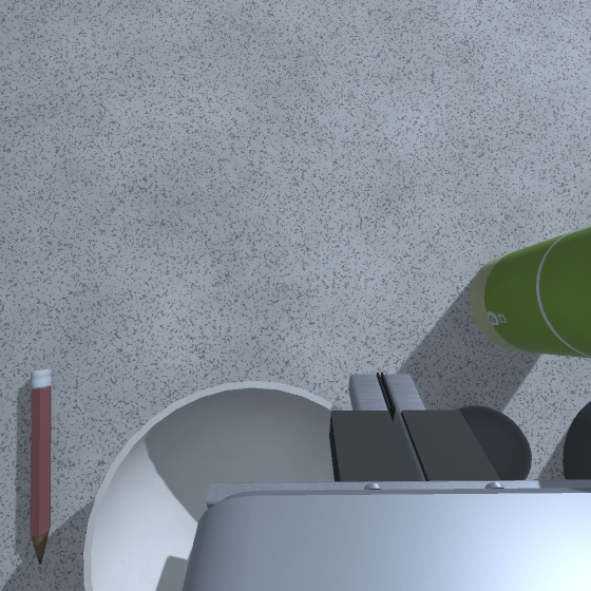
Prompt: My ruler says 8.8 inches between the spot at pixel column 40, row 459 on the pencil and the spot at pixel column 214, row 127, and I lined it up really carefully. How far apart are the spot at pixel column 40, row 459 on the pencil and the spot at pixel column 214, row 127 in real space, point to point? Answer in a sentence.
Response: The 3D distance between the spot at pixel column 40, row 459 on the pencil and the spot at pixel column 214, row 127 comes to 8.8 inches.

